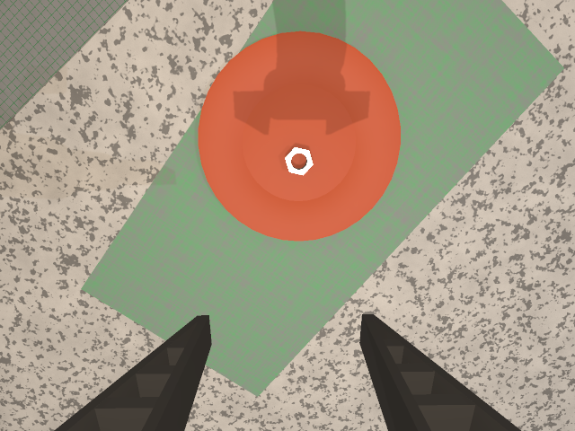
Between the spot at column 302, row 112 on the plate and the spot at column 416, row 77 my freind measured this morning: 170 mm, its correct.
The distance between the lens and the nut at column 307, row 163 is 404 mm.
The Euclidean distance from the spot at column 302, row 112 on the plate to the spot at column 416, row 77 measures 170 mm.
